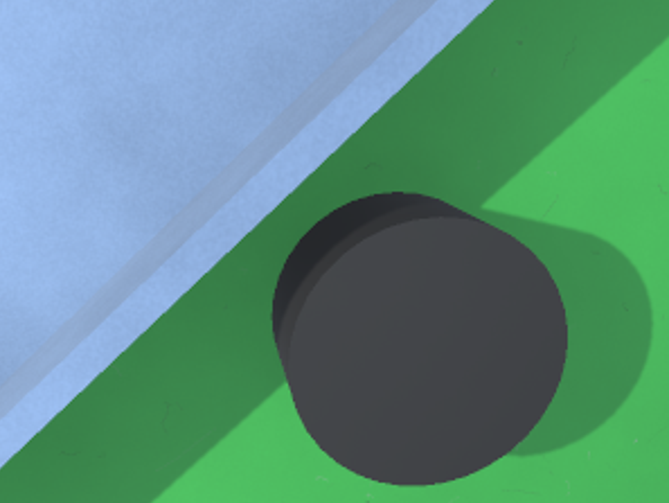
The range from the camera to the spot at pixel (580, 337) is 0.175 meters.
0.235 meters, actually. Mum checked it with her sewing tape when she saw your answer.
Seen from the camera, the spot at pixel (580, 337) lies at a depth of 0.235 meters.
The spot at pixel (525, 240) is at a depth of 0.224 meters.
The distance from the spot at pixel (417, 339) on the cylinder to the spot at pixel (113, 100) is 0.096 meters.
